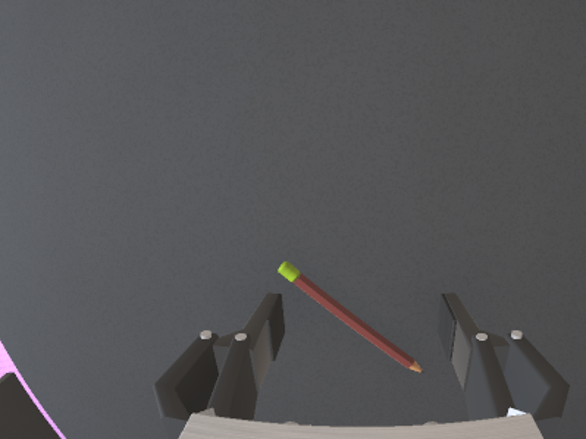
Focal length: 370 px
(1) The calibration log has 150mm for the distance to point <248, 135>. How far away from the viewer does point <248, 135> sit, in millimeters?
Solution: 150
